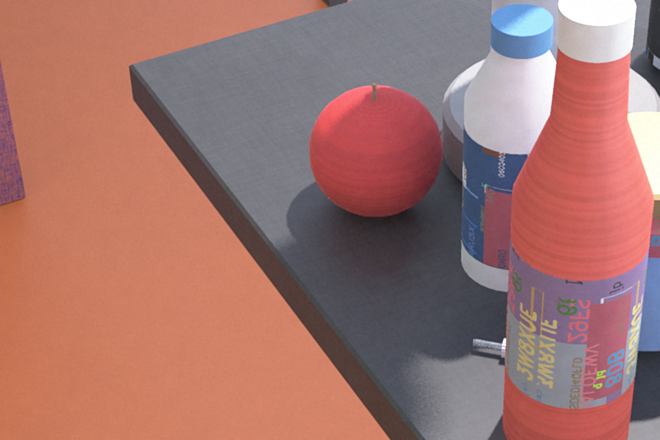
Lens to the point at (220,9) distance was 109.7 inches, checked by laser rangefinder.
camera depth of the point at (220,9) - 109.7 inches.
